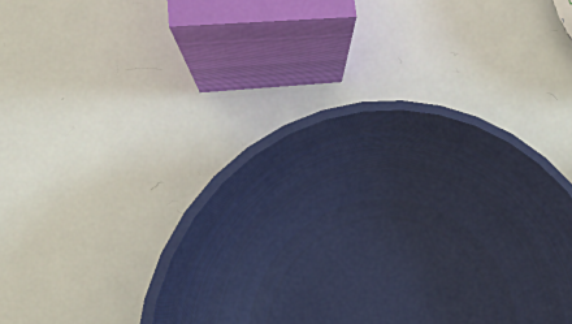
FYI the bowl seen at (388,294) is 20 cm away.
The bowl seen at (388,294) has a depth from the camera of 20 cm.
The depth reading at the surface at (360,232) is 20.5 cm.
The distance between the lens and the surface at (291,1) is 17.1 cm.
